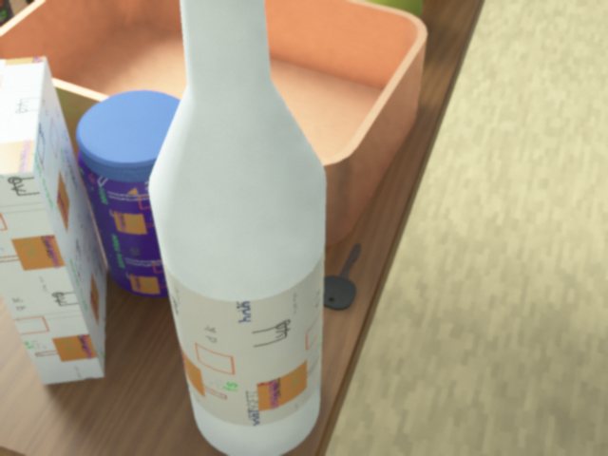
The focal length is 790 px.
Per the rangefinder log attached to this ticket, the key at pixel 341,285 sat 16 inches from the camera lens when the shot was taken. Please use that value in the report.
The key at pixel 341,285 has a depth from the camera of 16 inches.
